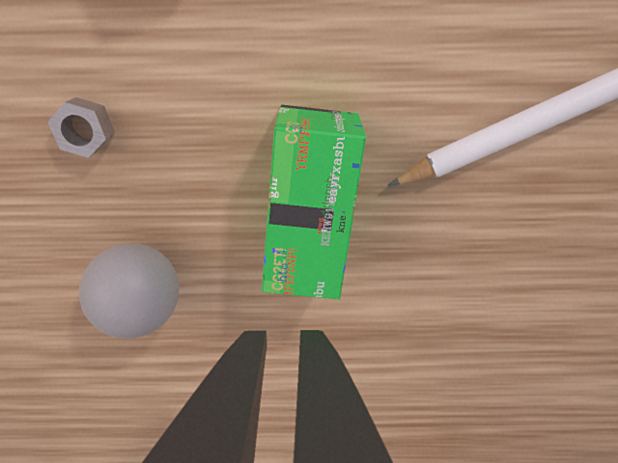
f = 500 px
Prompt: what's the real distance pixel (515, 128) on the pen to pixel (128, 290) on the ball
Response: 6in

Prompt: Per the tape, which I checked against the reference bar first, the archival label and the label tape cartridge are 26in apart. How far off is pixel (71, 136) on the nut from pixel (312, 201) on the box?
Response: 4in

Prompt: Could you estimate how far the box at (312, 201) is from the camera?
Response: 7in

